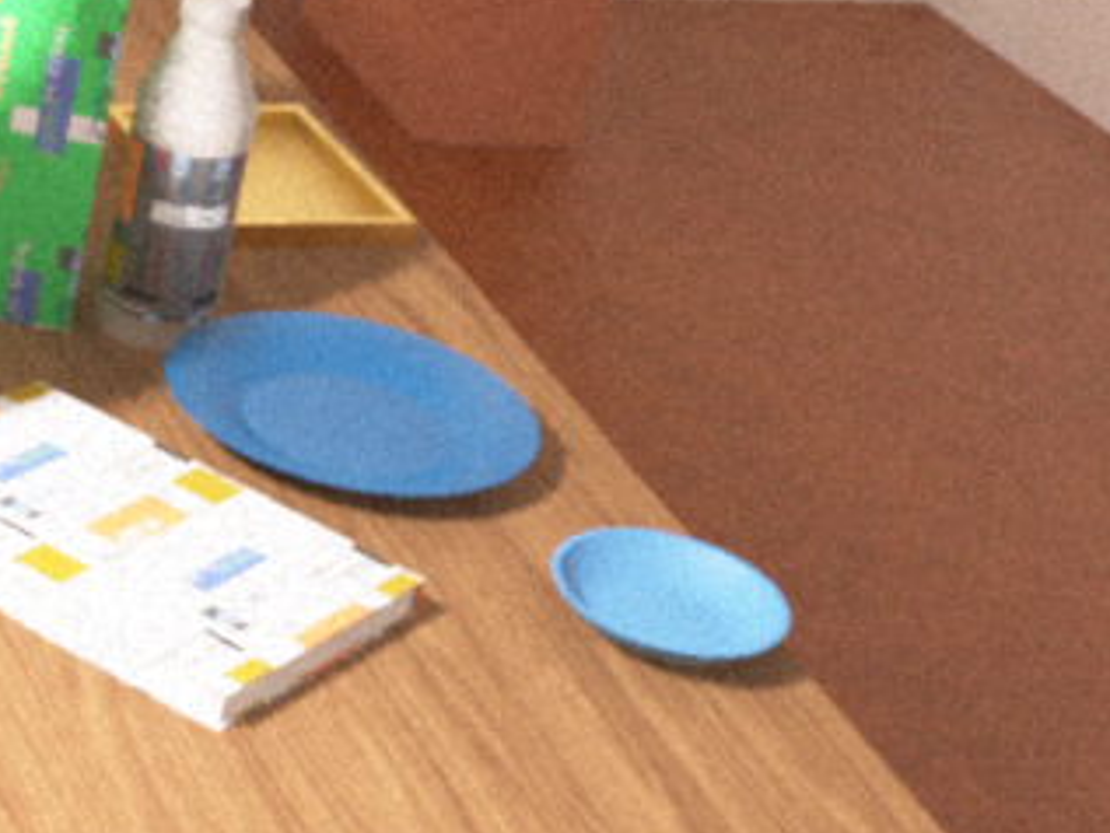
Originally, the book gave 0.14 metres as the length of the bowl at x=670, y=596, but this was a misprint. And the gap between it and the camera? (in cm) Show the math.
Real size: about 10.0 cm
Opposite edges: (553, 558), (782, 635)
Size in the image = sqrt((782 - 553)^2 + (635 - 558)^2) = 242 px
Focal length: about 3410 px
Distance = focal length * real size / size in the image = 3410 * 10.0 / 242 = 140.9 cm
